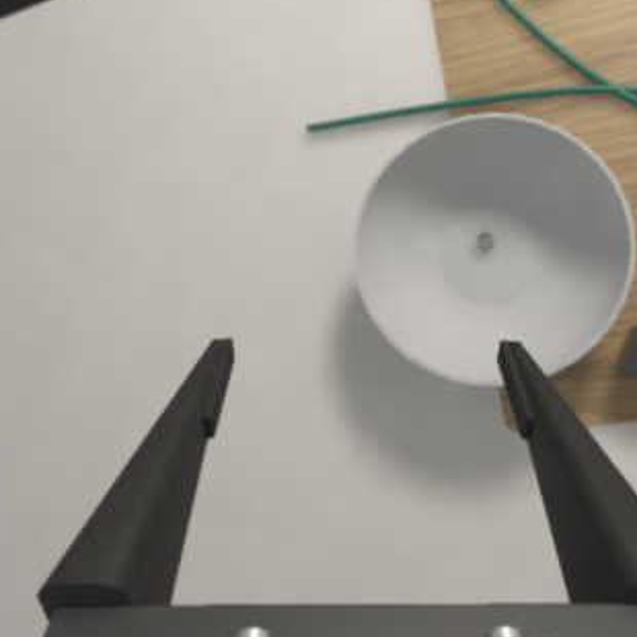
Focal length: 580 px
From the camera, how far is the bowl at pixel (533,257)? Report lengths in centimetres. 41.7 centimetres
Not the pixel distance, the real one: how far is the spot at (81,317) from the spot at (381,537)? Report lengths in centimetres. 33.4 centimetres
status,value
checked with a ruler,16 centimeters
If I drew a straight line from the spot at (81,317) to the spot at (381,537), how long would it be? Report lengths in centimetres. 16 centimetres
